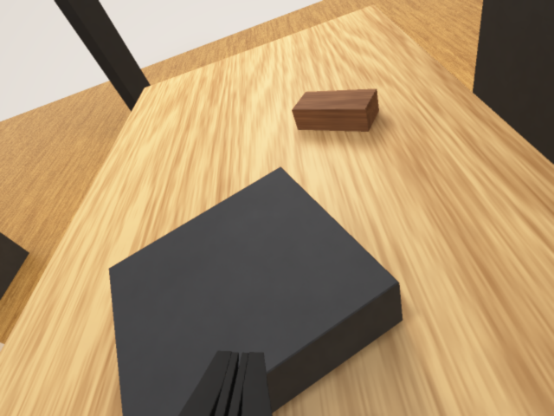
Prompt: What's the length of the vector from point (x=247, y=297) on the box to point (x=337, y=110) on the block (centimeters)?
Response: 26.2

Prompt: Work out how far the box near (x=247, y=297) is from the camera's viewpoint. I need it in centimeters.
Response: 21.8

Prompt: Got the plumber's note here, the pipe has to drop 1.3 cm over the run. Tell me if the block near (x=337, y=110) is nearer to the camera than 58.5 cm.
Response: Yes

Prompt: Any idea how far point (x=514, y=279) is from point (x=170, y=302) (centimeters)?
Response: 24.3

